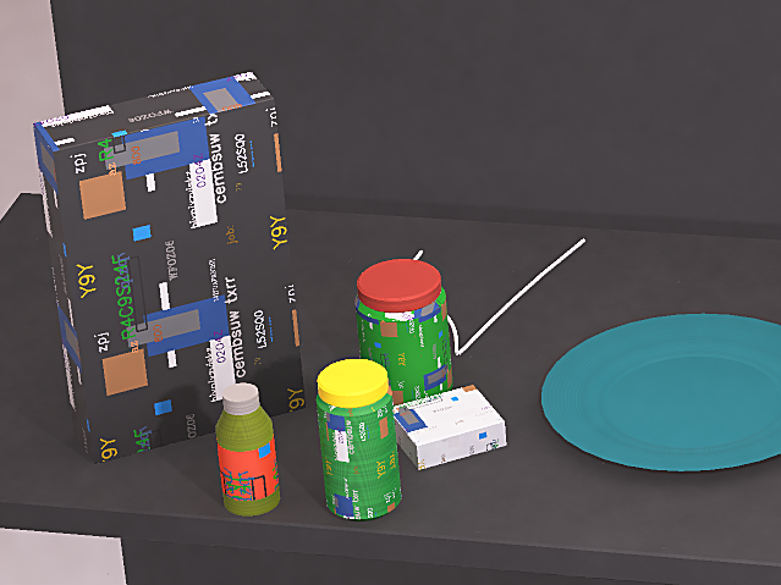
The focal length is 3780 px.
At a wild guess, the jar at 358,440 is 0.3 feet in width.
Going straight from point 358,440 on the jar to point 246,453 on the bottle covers 0.3 feet.
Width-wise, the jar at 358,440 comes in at 0.2 feet.
